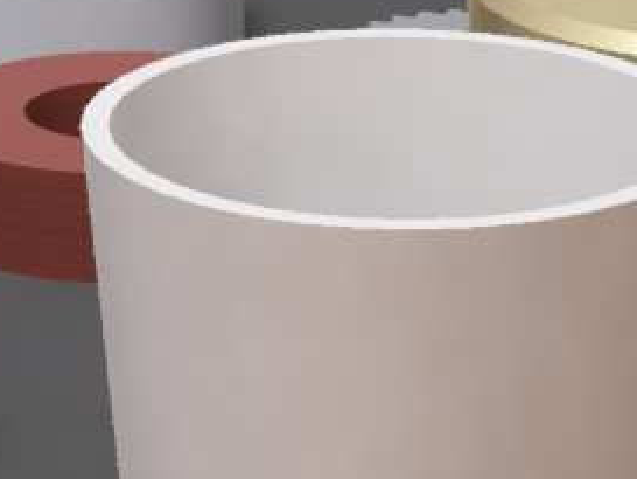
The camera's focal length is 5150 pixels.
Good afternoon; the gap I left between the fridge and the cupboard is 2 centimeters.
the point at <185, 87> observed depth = 59 centimeters
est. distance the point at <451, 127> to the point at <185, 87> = 3 centimeters
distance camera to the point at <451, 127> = 61 centimeters
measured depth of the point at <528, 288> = 55 centimeters
